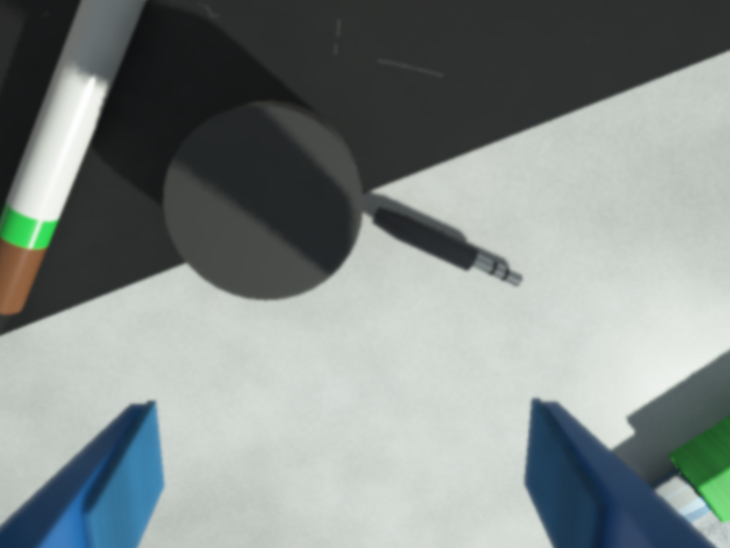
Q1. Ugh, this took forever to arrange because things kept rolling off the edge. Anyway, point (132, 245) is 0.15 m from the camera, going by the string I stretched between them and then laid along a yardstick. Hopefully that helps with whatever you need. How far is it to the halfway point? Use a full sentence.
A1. That would be 0.075 m.

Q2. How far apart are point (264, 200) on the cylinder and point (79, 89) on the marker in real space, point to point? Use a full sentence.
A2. The segment joining point (264, 200) on the cylinder and point (79, 89) on the marker has a length of 0.048 m.

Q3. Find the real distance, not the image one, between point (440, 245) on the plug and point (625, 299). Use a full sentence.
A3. A straight line from point (440, 245) on the plug to point (625, 299) would be 0.055 m long.

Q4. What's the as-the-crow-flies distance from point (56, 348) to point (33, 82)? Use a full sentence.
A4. Measured point to point, point (56, 348) and point (33, 82) are 0.069 m apart.

